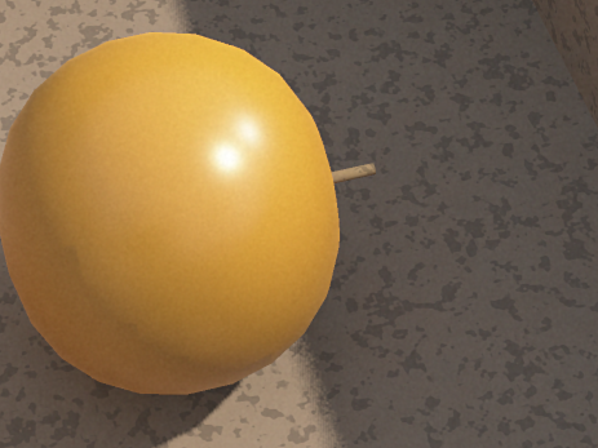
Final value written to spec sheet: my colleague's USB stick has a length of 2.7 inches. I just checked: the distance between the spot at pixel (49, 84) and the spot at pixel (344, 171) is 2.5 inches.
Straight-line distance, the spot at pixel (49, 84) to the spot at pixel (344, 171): 2.5 inches.
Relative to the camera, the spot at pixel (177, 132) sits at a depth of 14.7 inches.
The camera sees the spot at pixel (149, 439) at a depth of 16.3 inches.
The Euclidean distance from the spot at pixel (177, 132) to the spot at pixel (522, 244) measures 4.2 inches.
